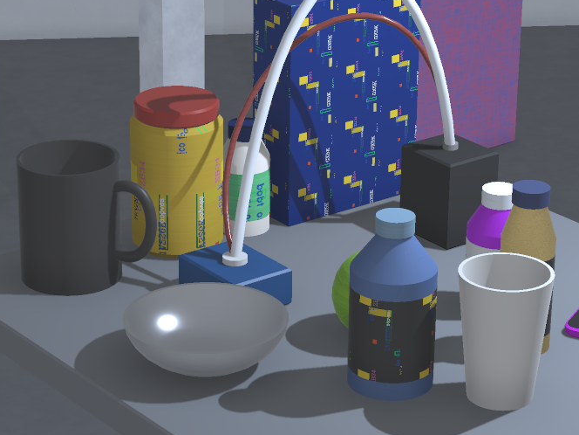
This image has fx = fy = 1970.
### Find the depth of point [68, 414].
328 centimeters

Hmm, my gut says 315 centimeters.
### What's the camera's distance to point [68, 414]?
328 centimeters

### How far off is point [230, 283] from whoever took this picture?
162 centimeters

